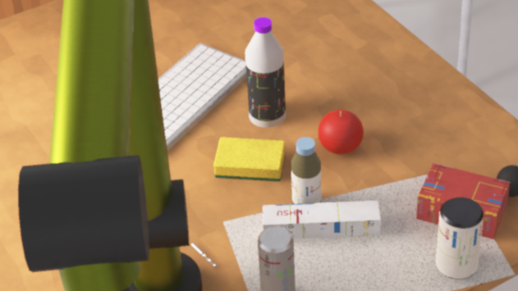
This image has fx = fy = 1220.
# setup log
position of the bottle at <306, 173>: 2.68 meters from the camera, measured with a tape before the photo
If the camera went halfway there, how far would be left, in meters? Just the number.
1.34
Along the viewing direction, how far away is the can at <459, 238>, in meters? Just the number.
2.52
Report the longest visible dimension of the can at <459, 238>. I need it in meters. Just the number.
0.18
